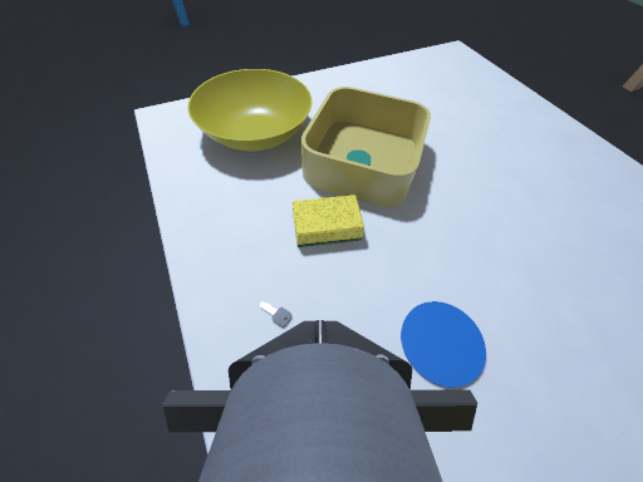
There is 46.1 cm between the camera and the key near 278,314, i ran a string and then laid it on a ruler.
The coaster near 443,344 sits 44.3 cm from the camera.
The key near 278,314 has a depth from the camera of 46.1 cm.
